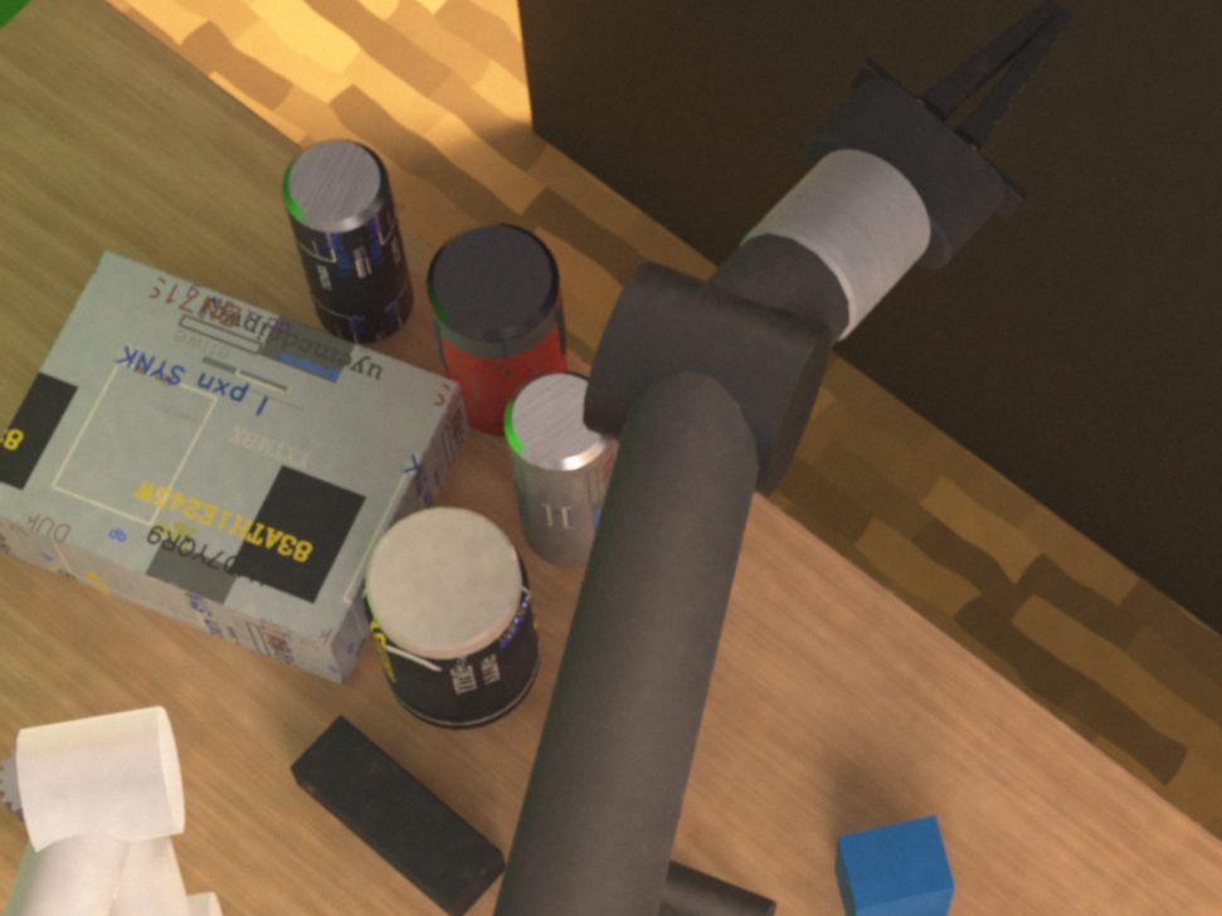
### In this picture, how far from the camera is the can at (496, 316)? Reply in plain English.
Approximately 1.44 m.

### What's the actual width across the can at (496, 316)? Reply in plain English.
0.06 m

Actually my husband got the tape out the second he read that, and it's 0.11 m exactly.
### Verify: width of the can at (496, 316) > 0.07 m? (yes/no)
Yes.

